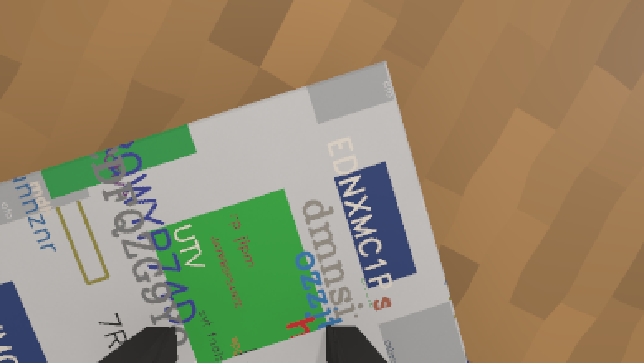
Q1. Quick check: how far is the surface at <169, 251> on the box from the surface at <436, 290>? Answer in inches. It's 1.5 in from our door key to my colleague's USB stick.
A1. 3

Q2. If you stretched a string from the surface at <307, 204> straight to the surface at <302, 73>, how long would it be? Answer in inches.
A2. 2.1

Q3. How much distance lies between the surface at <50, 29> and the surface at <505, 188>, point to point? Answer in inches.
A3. 6.4

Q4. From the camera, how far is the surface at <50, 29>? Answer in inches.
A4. 6.2

